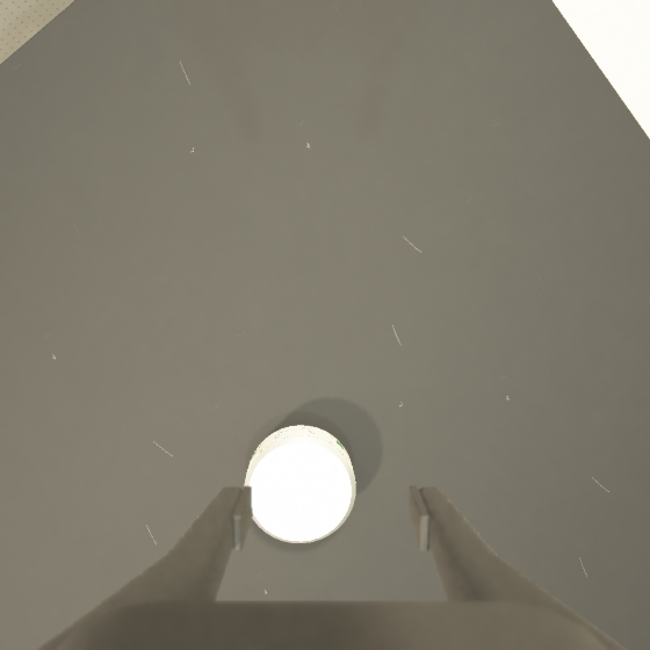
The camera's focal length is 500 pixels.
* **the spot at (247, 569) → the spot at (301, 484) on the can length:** 10 cm
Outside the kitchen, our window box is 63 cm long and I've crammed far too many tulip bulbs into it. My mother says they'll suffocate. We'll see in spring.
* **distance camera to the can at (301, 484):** 38 cm
